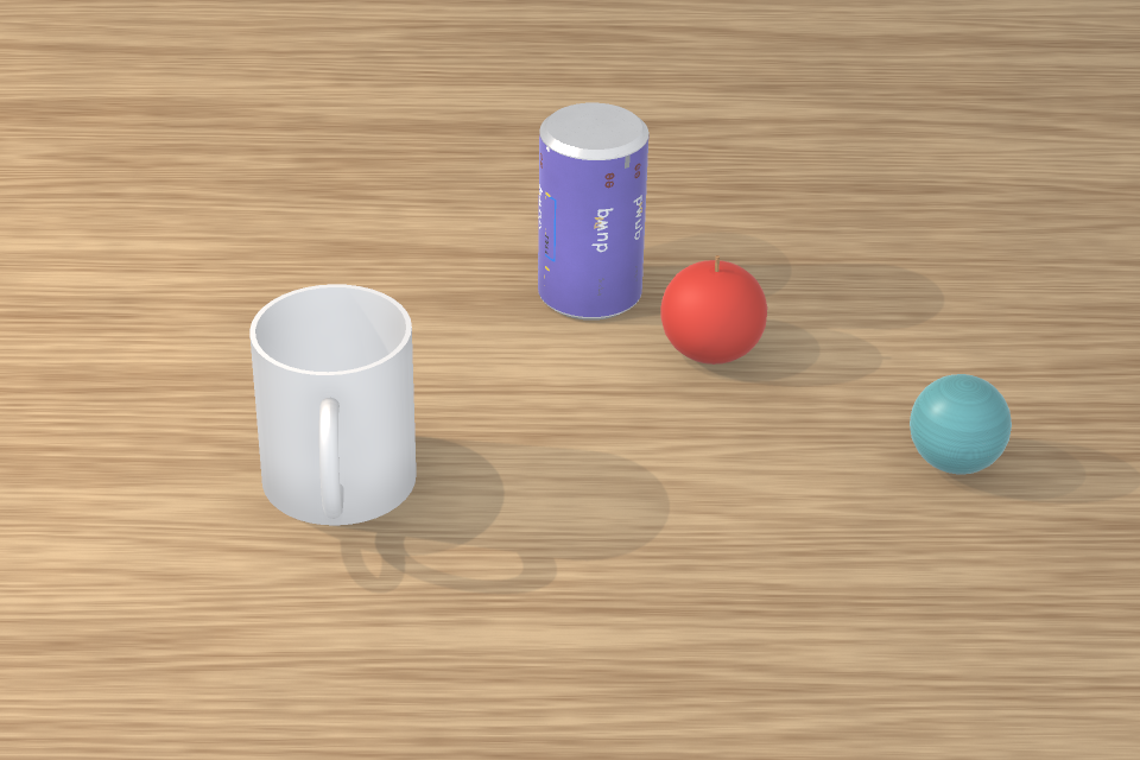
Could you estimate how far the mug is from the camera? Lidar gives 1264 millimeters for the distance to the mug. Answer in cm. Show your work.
Depth = 126.4 cm (as stated)
So the depth is 126.4 cm.
